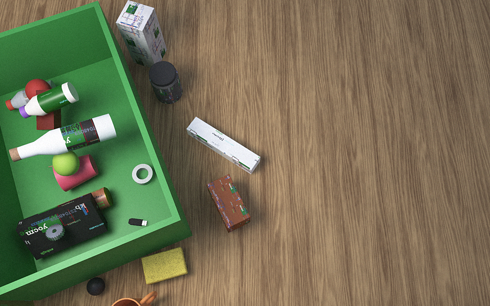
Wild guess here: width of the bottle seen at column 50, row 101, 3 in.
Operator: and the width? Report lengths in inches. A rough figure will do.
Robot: 2 in
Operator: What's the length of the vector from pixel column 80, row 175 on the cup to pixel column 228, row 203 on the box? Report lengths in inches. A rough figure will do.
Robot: My estimate is 15 in.
